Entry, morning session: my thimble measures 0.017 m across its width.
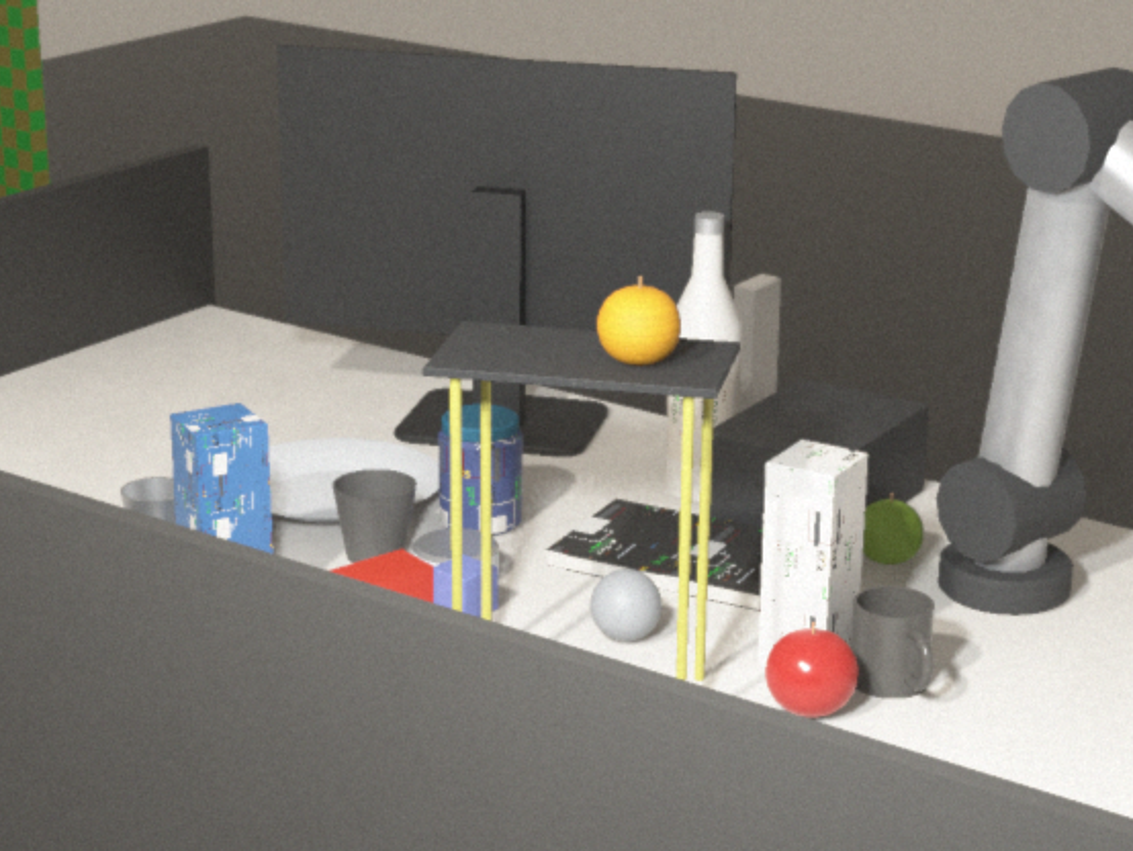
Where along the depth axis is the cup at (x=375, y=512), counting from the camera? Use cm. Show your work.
Physical size ≈ 7.0 cm
Endpoints: (341, 519), (411, 505)
Apparent size = √((411 - 341)² + (519 - 505)²) = 71 px
Focal length ≈ 2510 px
Depth = focal length × physical size / apparent size = 2510 × 7.0 / 71 = 247.5 cm
